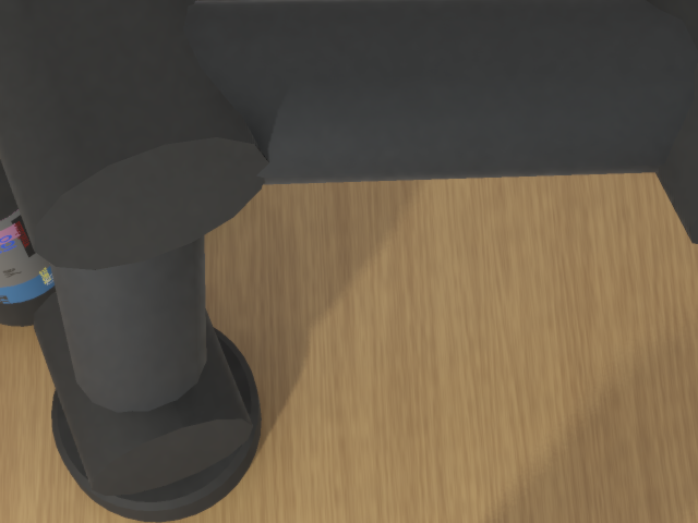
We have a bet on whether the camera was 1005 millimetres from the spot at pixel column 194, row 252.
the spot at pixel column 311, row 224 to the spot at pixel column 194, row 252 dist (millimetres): 321
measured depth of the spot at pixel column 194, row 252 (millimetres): 727
